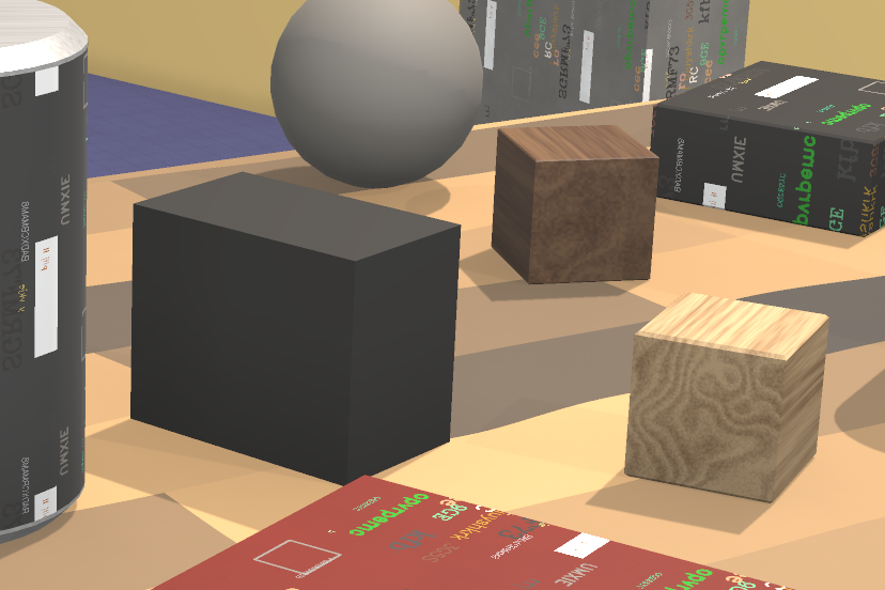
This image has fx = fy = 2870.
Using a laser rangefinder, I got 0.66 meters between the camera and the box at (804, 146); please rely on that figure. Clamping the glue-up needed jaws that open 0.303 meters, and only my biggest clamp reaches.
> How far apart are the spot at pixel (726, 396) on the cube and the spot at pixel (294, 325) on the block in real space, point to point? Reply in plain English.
Measured in 3D, the distance from the spot at pixel (726, 396) on the cube to the spot at pixel (294, 325) on the block is 0.076 meters.
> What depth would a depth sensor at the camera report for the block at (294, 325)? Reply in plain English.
The depth of the block at (294, 325) is 0.5 meters.
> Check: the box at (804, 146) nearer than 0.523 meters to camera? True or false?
False.
